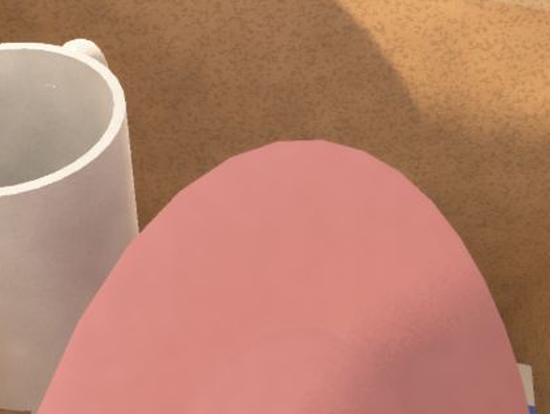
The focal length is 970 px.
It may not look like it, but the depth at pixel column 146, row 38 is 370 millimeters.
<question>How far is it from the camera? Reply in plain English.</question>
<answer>The camera is 370 millimeters from pixel column 146, row 38.</answer>
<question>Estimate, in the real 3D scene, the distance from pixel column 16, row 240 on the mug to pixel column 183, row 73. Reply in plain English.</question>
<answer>I get 154 millimeters.</answer>
